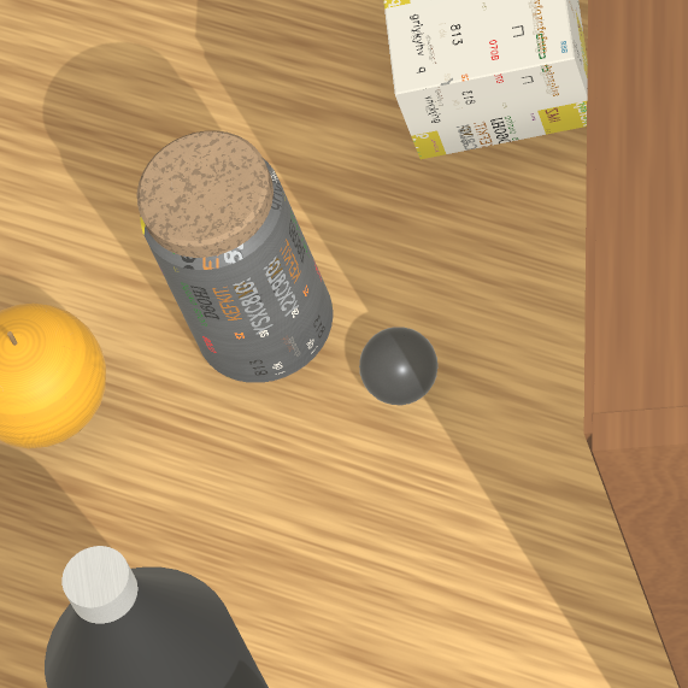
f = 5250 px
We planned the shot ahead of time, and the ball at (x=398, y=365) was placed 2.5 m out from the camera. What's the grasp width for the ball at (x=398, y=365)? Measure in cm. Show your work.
Depth = 250.0 cm (given)
Edges: (359, 365), (436, 365)
Size in pixels = 436 - 359 = 77 px
True size = depth × size in pixels / focal length = 250.0 × 77 / 5250 = 3.7 cm
